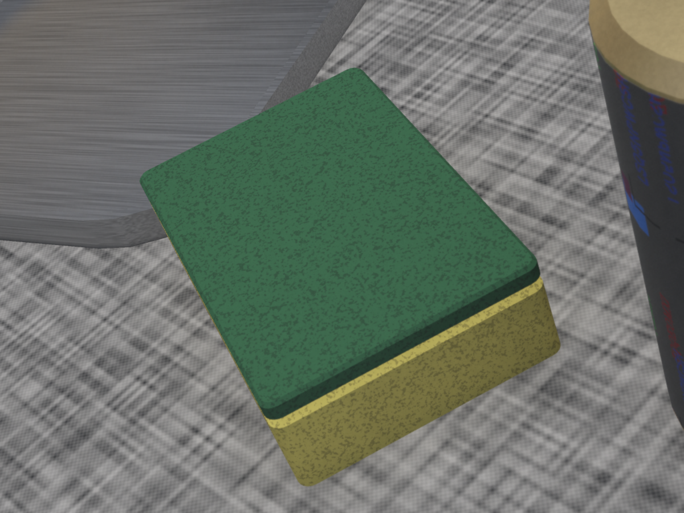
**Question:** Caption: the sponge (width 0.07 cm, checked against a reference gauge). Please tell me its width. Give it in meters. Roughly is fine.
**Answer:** About 0.07 m, going by the photo. Is 0.07 cm a typo?

